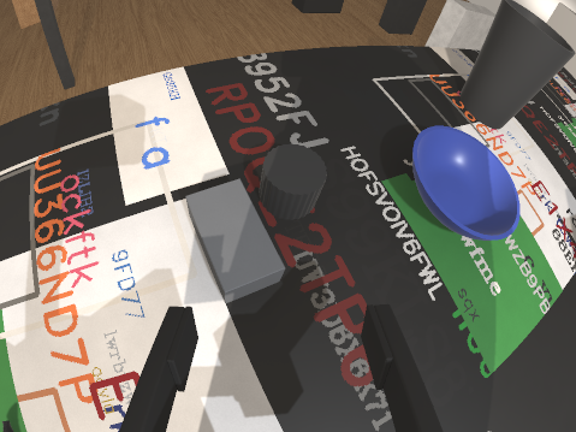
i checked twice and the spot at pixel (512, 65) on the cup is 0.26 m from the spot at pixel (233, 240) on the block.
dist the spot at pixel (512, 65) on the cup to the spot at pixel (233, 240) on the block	0.26 m
